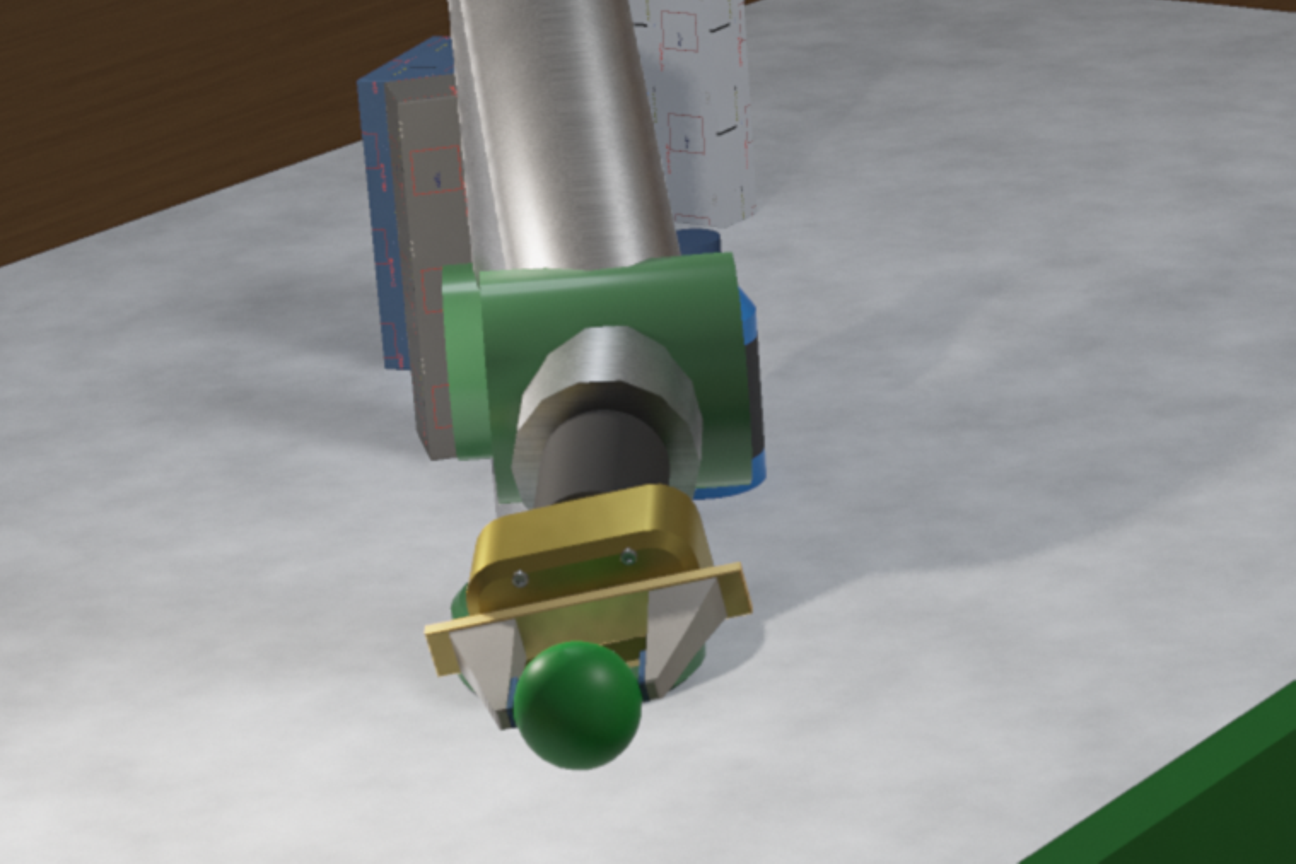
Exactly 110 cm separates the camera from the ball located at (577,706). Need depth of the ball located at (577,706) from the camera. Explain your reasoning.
Distance from the camera ~ 110.0 cm, as given
No estimate is needed, so the answer is 110.0 cm.
